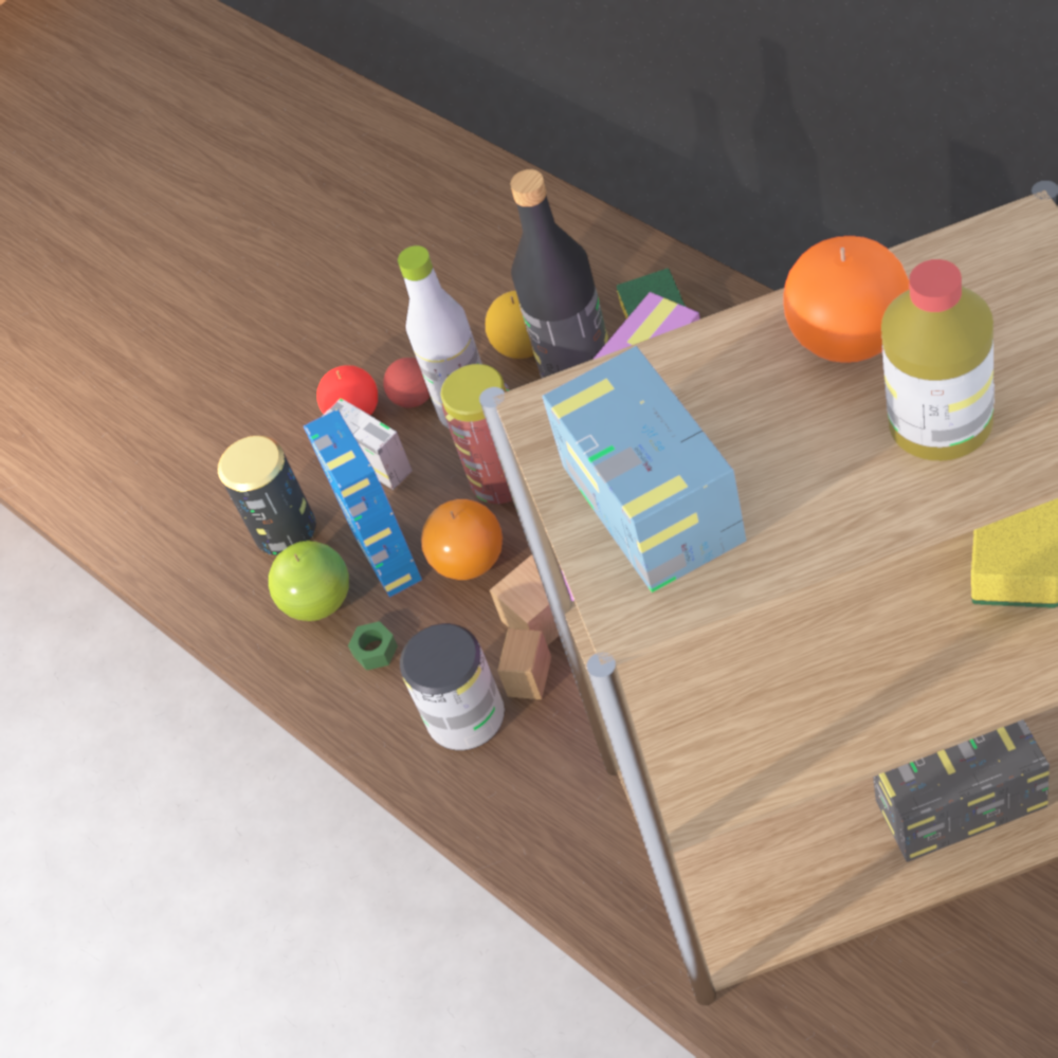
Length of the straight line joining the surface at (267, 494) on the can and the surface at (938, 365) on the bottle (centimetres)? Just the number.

88.5

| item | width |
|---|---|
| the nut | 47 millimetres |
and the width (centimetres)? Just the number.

4.7

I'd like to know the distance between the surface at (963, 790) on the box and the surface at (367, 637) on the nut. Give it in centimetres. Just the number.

59.1

